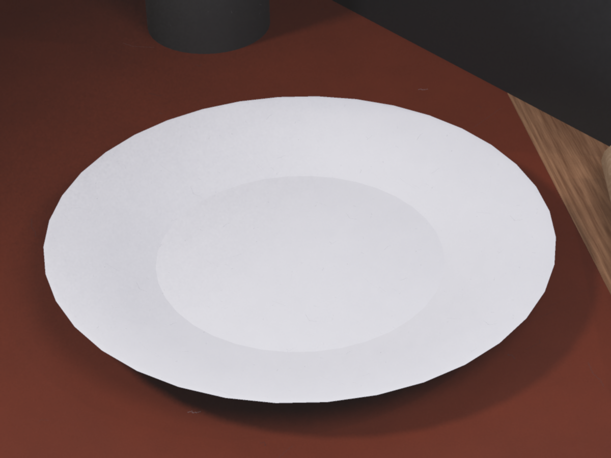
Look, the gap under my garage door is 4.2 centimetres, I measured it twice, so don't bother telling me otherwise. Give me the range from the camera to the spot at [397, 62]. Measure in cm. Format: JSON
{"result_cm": 88.6}
